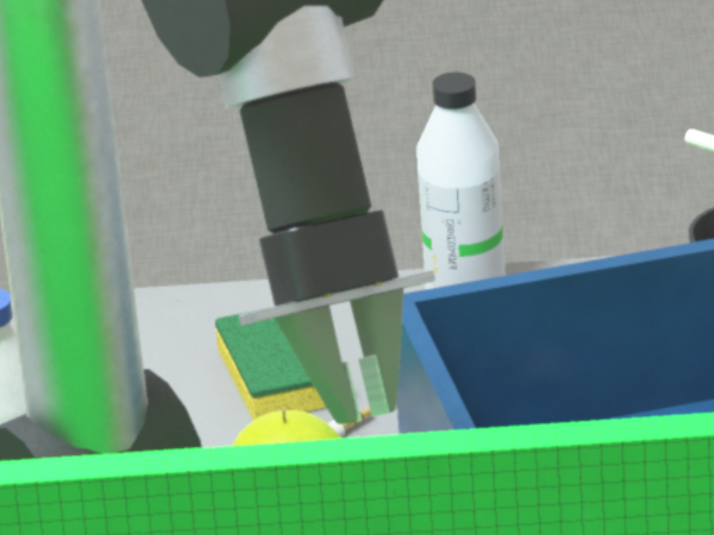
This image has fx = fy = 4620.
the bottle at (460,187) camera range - 3.2 m.
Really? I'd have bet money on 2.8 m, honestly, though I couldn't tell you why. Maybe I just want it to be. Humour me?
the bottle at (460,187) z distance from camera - 3.2 m.
